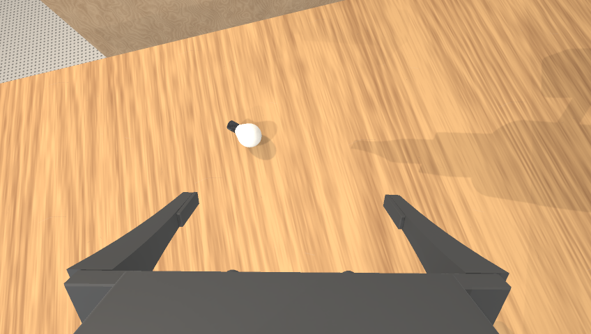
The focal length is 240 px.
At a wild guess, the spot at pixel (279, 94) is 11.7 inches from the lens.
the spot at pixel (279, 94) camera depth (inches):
11.9
